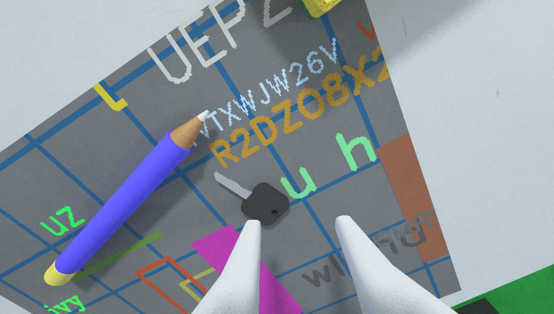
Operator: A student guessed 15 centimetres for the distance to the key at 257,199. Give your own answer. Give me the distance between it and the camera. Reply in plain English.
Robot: Its depth is about 12.8 centimetres.
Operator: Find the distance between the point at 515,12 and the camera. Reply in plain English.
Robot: Maybe 10 centimetres.
